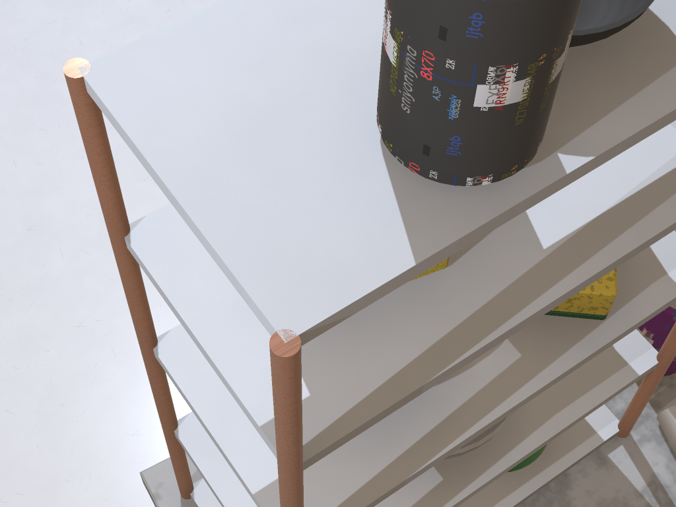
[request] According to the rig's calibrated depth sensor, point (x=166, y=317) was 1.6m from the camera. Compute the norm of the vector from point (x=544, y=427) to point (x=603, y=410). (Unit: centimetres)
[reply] 15.2 centimetres
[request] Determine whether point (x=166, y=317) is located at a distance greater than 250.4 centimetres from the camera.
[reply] no
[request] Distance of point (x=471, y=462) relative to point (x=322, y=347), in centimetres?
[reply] 25.5 centimetres
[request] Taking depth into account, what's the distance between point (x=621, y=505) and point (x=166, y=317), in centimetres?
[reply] 89.2 centimetres
